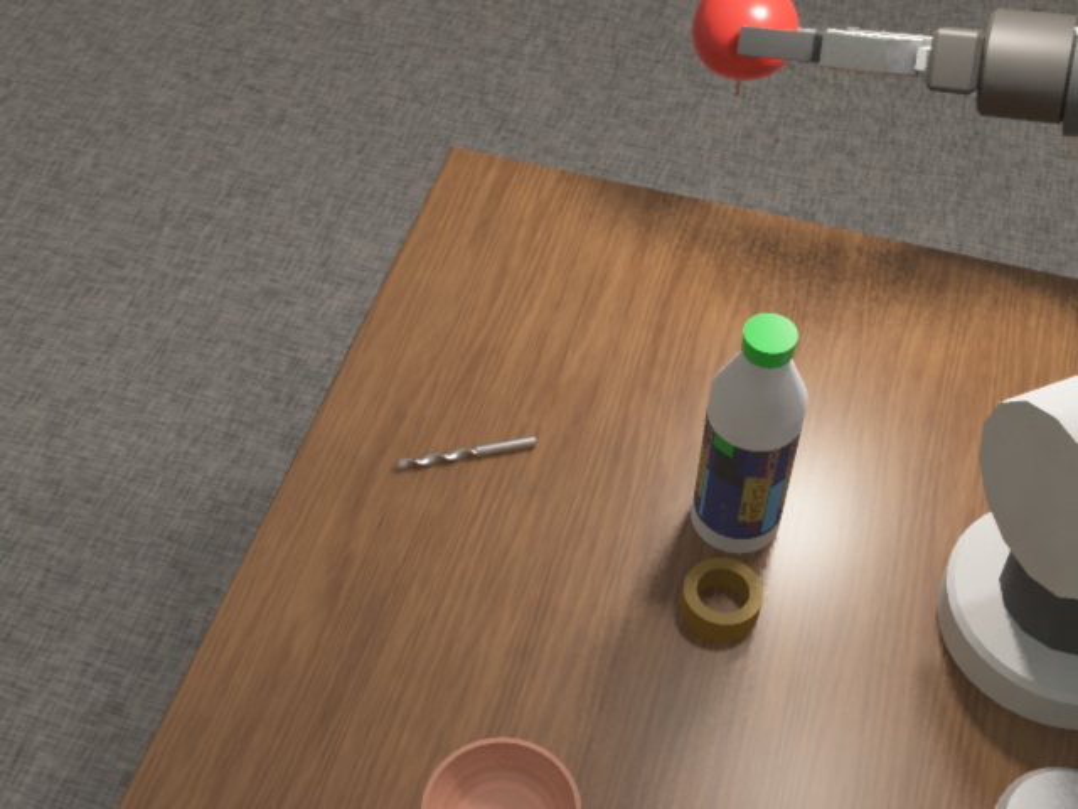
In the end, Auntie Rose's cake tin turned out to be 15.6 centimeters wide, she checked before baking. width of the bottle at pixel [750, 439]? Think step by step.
Distance ≈ 91.8 cm
Edges: (704, 422), (798, 443)
Size in pixels = √((798 - 704)² + (443 - 422)²) = 96 px
Focal length ≈ 1580 px
True size = distance × size in pixels / focal length = 91.8 × 96 / 1580 = 5.6 cm
